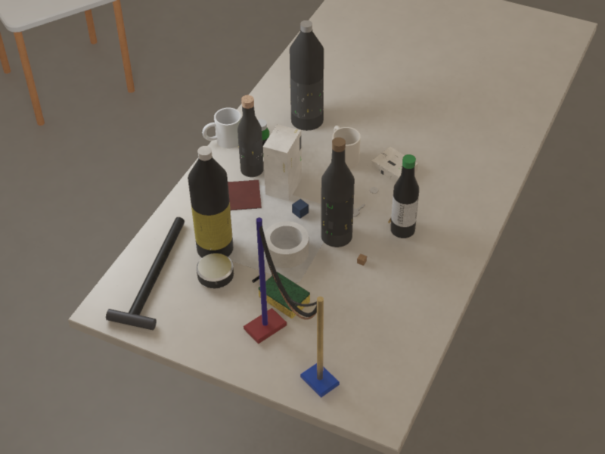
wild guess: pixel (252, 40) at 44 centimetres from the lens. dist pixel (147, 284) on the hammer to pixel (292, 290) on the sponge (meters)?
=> 0.33 m
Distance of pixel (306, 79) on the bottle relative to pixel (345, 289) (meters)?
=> 0.59 m
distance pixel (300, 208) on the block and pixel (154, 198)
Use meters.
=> 1.27 m
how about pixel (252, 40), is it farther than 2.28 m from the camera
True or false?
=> true
